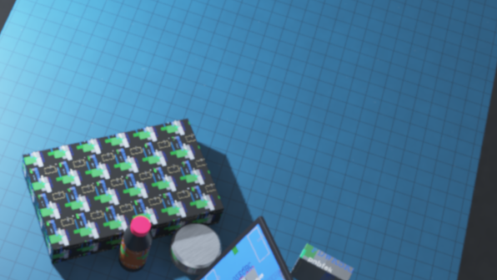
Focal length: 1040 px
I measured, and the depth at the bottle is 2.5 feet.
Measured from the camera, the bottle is 2.5 feet away.
